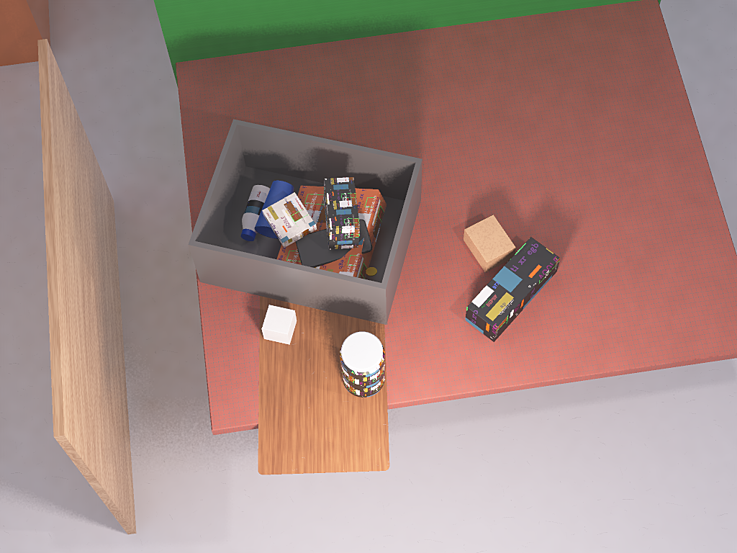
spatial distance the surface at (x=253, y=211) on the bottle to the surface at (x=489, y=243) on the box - 0.5 m
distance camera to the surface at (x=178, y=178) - 3.44 m
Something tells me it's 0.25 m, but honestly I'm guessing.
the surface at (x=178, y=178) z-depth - 3.44 m
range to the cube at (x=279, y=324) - 2.53 m
